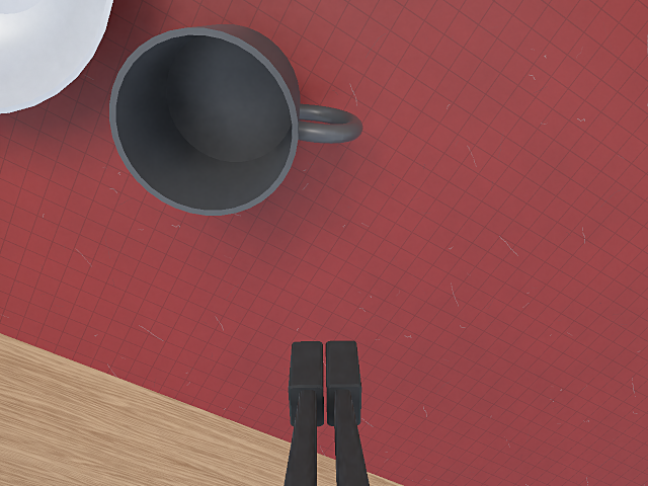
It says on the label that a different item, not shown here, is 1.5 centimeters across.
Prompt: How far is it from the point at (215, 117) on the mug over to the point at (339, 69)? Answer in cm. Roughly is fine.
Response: About 9 centimeters, straight-line.

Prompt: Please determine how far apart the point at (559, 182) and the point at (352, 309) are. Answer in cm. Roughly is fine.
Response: I get 18 centimeters.

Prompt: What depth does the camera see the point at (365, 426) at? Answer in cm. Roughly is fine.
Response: Looks like 45 centimeters.

